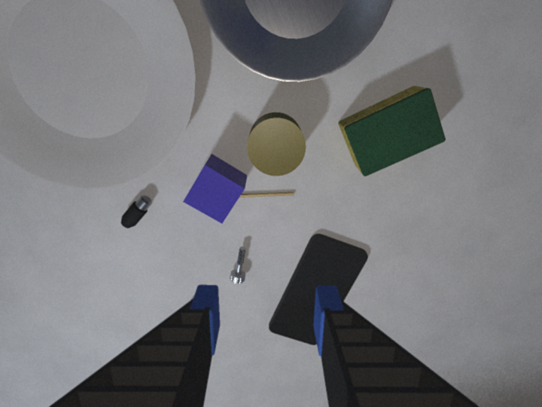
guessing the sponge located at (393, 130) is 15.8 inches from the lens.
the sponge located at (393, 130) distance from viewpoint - 13.4 inches
